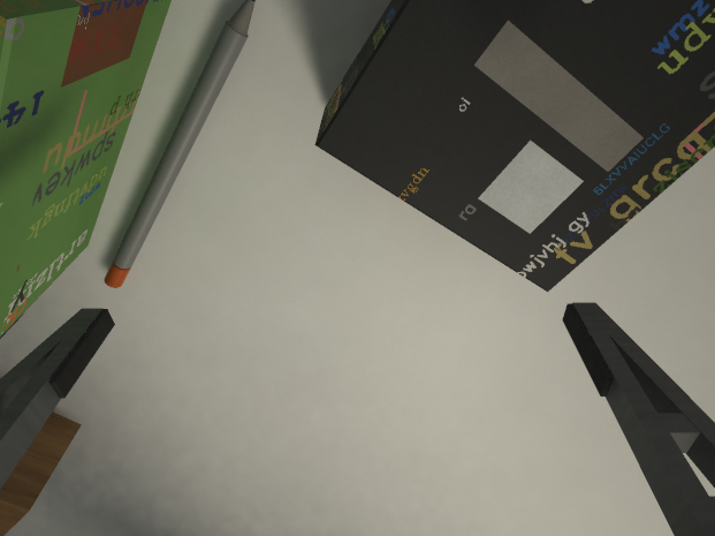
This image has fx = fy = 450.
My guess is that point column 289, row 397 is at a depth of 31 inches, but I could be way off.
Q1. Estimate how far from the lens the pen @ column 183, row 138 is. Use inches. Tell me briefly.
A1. Around 6 inches.

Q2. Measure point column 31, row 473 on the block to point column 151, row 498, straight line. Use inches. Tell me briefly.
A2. It's about 3.7 inches.

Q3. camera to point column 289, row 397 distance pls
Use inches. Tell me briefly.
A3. I'd estimate 9.5 inches.

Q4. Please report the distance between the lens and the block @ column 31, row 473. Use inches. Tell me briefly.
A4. It's roughly 8.9 inches from the lens.

